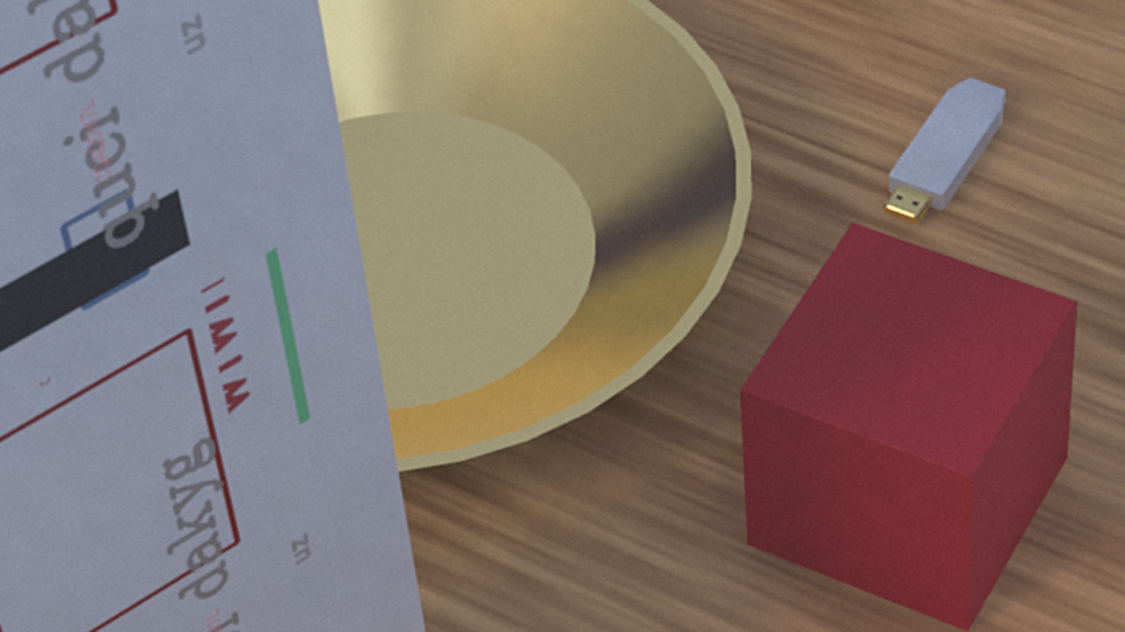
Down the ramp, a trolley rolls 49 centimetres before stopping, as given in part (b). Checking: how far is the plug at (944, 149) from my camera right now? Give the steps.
True span ≈ 1.4 cm
Opposite edges: (918, 133), (970, 169)
Span in the image = √((970 − 918)² + (169 − 133)²) = 63 px
Focal length ≈ 3250 px
Distance from the camera = focal length × true span ÷ span in the image = 3250 × 1.4 ÷ 63 = 72.2 cm
